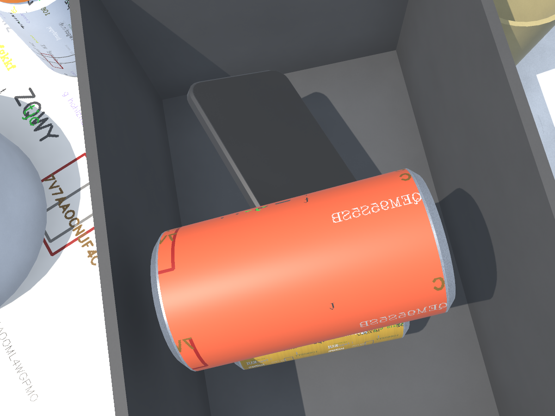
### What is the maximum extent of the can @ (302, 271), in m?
approx. 0.121 metres

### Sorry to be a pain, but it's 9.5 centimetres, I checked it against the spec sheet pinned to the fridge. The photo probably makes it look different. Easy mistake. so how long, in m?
0.095 metres

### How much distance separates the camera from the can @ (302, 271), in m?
approx. 0.177 metres

